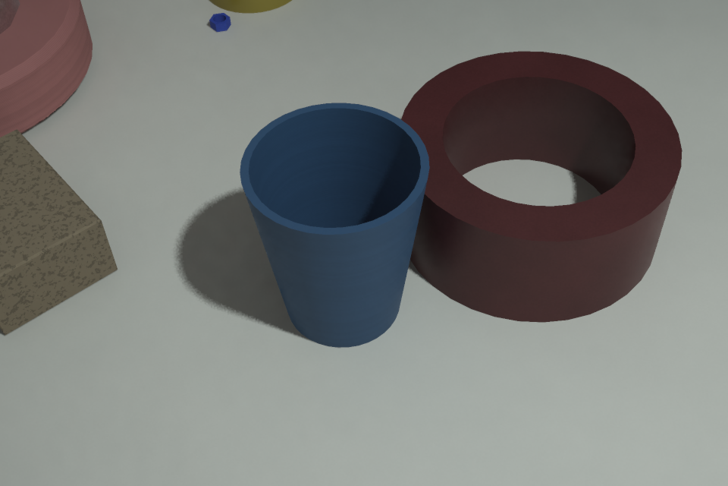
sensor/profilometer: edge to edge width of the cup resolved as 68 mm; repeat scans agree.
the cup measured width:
68 mm
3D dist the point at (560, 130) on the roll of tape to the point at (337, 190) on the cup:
127 mm
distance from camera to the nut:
579 mm
